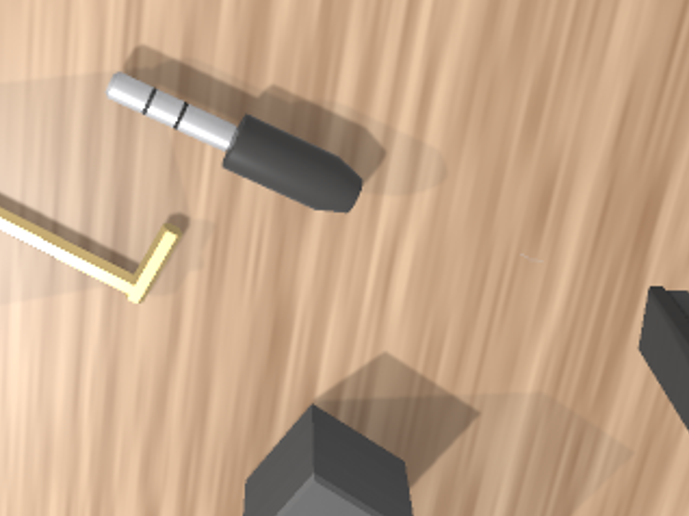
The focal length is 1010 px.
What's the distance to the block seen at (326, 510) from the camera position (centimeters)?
23.7cm

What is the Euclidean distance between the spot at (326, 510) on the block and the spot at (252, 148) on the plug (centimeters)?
8.5cm

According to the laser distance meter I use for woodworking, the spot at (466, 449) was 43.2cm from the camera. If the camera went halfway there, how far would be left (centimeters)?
21.6cm

